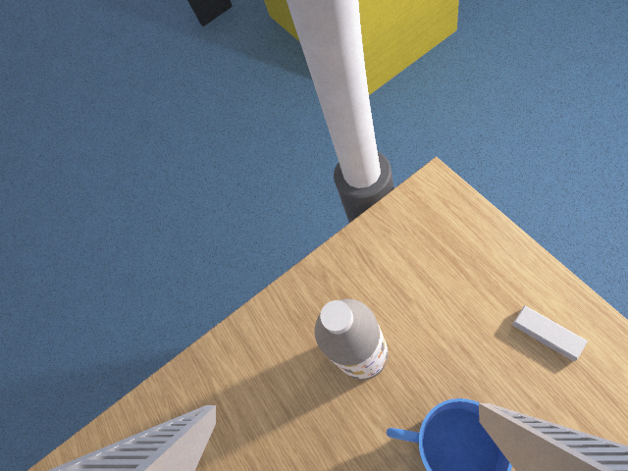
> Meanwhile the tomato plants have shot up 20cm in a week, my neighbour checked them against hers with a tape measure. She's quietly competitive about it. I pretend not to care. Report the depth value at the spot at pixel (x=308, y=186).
about 179cm
